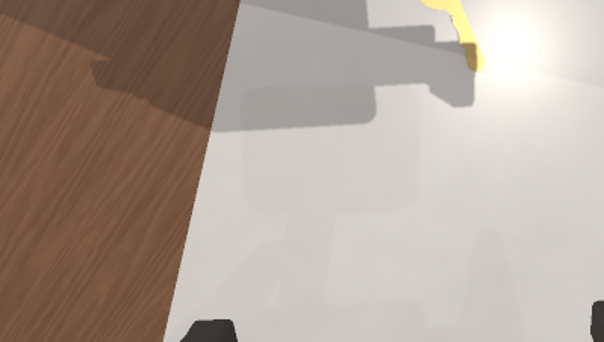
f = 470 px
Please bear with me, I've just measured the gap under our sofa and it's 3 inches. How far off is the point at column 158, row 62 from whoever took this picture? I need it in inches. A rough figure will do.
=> 8 inches
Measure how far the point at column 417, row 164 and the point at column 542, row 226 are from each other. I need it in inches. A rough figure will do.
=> 3 inches
